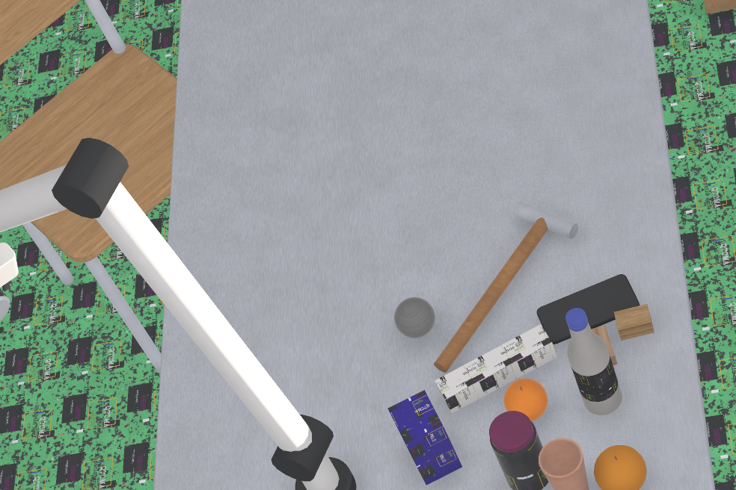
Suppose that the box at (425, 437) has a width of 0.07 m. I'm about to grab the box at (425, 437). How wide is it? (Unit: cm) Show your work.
Actual size = 7.0 cm, as given
No estimate is needed, so the answer is 7.0 cm.
